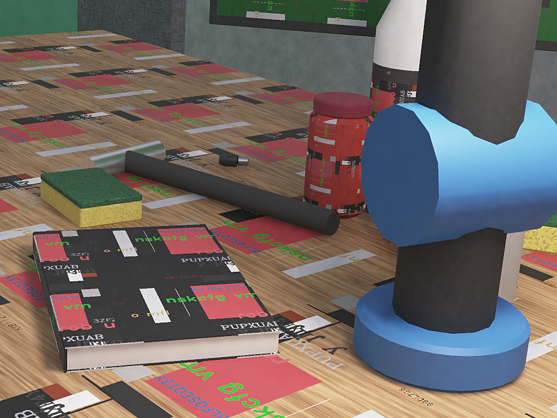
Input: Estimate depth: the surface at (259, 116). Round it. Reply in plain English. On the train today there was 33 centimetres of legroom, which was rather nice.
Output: The range from the camera to the surface at (259, 116) is 148 centimetres.
